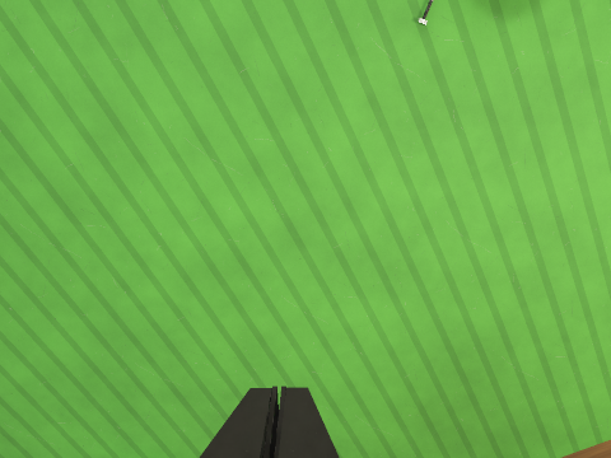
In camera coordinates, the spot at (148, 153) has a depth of 34.5 cm.
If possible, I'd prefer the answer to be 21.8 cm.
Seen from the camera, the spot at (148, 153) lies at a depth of 34.5 cm.
